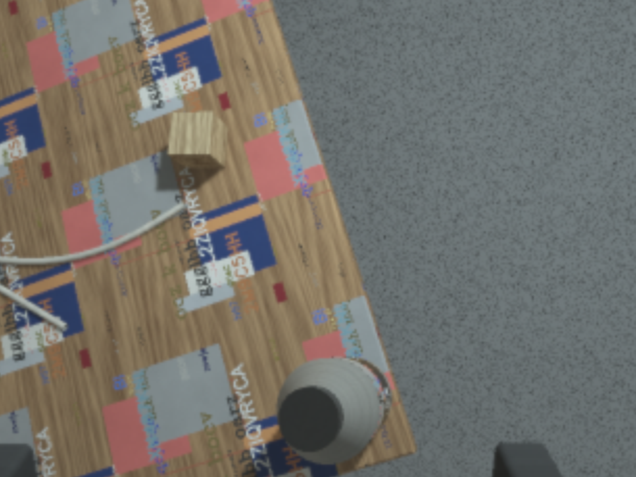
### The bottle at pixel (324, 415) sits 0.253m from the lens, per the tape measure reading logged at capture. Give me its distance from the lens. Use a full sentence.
The camera is separated from the bottle at pixel (324, 415) by 0.253m.

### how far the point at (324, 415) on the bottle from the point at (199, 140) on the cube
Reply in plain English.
Straight-line distance, the point at (324, 415) on the bottle to the point at (199, 140) on the cube: 0.227m.

